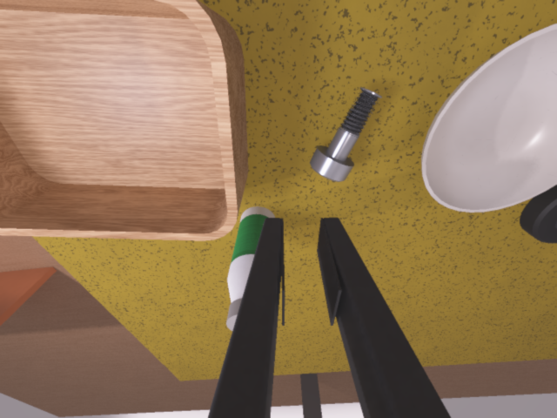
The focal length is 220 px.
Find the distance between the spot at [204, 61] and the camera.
7 inches

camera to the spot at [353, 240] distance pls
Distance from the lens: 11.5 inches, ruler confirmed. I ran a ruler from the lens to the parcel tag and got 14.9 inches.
11.5 inches

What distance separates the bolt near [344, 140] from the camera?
7.4 inches

